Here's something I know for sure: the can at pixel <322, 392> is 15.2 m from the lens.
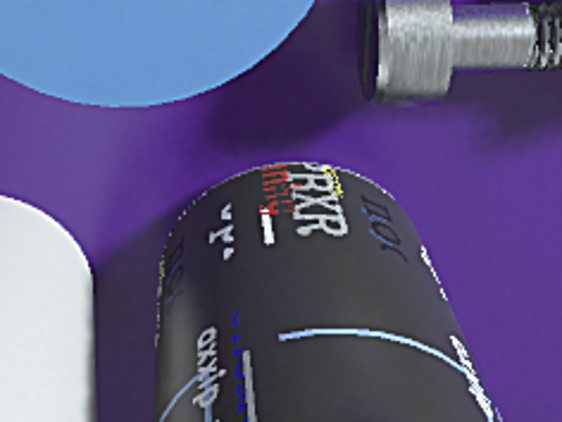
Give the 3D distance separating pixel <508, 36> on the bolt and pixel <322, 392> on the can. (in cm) 9.1 cm.
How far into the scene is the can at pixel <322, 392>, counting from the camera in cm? 15.2 m can't be right. It looks like about 15.2 cm.
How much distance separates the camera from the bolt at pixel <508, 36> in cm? 19 cm.
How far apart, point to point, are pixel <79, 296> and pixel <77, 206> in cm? 2.7 cm.
